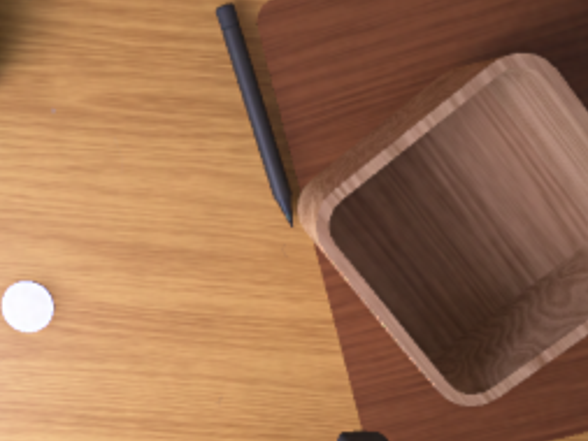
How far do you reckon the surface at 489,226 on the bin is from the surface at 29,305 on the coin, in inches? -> 8.3
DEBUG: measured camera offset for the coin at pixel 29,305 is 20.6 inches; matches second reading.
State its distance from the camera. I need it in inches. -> 20.6
